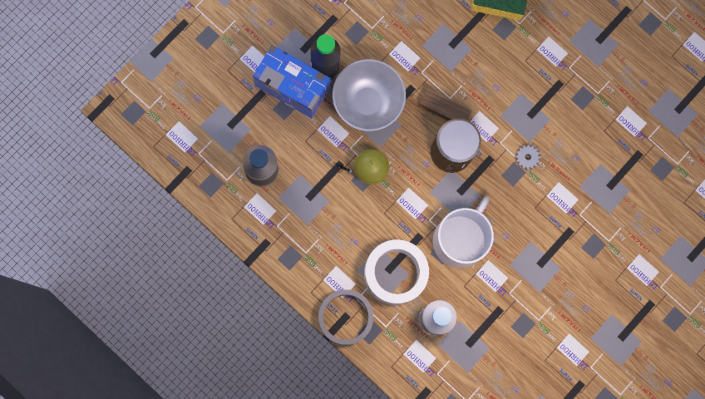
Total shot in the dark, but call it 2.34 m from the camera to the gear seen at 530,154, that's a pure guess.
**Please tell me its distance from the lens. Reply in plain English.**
The depth is 2.02 m.

